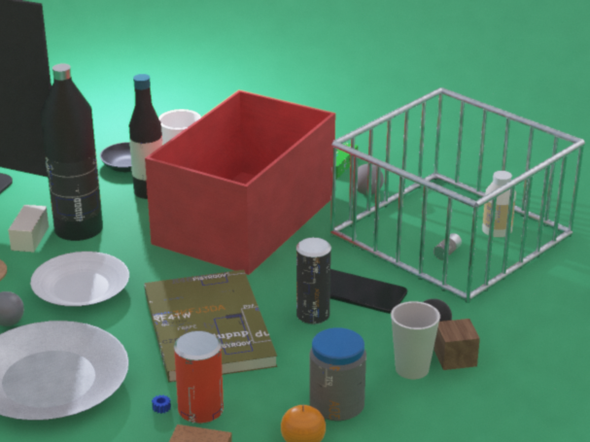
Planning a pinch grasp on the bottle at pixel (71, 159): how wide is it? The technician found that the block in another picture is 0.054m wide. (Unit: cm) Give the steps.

Distance from the camera ≈ 224.7 cm
Edges: (45, 155), (95, 149)
Span in pixels = √((95 − 45)² + (155 − 149)²) = 50 px
Focal length ≈ 1320 px
Physical span = distance from the camera × span in pixels ÷ focal length = 224.7 × 50 ÷ 1320 = 8.5 cm
